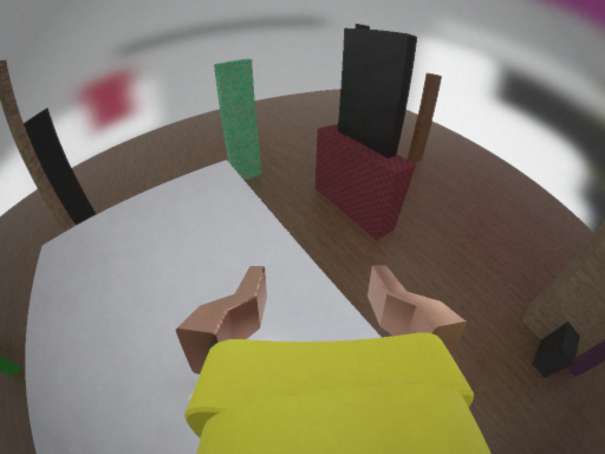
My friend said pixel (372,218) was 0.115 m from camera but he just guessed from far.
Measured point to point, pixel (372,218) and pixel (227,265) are 1.286 m apart.
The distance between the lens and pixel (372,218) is 1.566 m.
